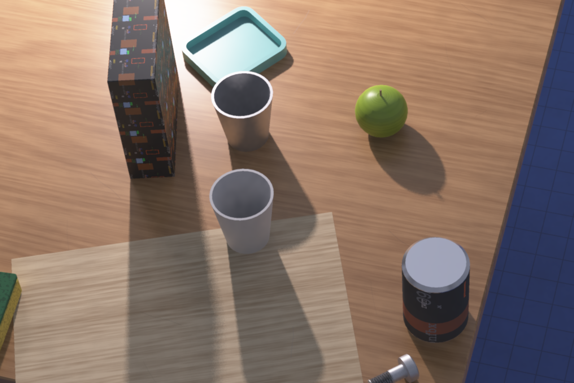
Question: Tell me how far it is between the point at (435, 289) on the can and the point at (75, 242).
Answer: roughly 1.5ft

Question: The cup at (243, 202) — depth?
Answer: roughly 6.5ft

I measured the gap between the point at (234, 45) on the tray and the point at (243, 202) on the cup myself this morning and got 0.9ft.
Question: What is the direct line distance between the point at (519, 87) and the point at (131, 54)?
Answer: roughly 1.6ft

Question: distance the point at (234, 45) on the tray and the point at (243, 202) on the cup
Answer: 0.9ft

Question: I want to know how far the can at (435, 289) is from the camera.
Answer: roughly 5.7ft

